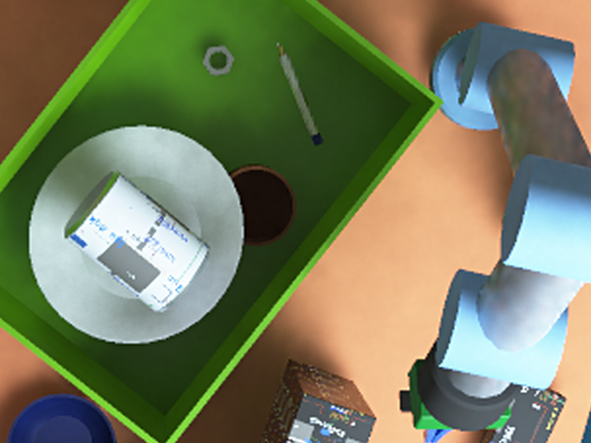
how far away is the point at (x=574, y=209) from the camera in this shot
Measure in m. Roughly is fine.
It's roughly 1.2 meters from the lens.
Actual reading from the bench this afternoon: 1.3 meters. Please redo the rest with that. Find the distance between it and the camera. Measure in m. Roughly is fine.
It's 1.3 meters away.
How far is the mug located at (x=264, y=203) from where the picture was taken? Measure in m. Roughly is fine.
The depth is 1.9 meters.
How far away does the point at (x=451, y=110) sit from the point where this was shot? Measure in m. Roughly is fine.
The depth is 1.9 meters.
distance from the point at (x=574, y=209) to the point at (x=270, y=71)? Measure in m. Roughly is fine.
0.7 meters
